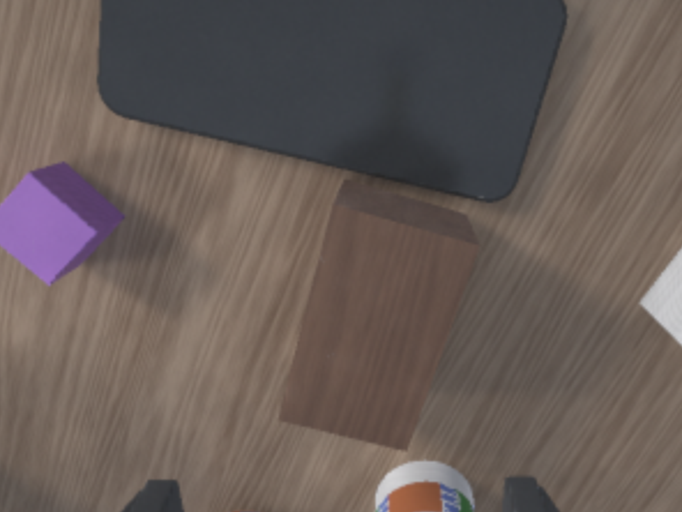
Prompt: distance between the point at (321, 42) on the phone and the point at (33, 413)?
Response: 8.4 inches

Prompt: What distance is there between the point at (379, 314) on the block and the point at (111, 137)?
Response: 5 inches

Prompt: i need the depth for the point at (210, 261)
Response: 9.9 inches

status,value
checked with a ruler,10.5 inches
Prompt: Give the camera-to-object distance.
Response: 10.5 inches

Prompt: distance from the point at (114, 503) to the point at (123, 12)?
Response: 9.4 inches

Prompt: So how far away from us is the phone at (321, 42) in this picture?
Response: 8.9 inches

